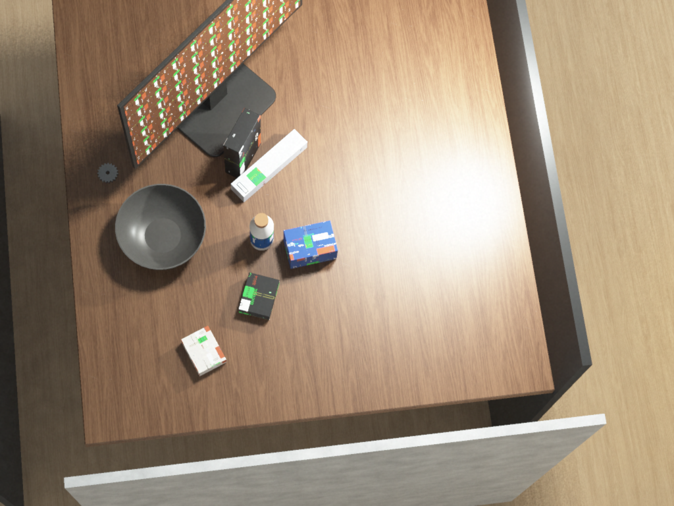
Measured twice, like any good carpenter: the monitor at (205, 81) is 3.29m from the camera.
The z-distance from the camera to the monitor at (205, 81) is 3.29m.
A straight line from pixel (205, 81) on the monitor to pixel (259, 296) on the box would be 0.52m long.
